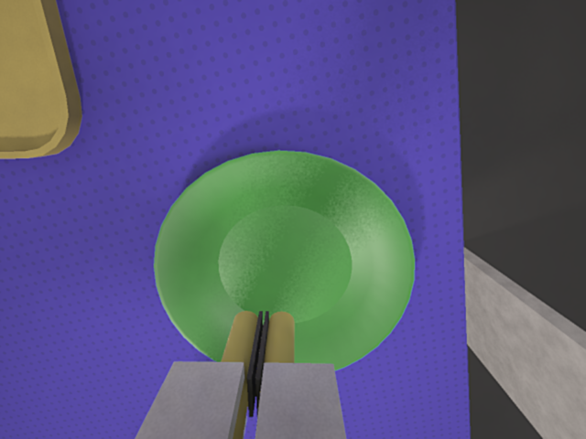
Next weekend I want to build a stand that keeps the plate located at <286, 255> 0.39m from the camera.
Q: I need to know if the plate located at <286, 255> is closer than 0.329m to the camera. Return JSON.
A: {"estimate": true}
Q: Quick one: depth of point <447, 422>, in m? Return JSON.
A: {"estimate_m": 0.28}
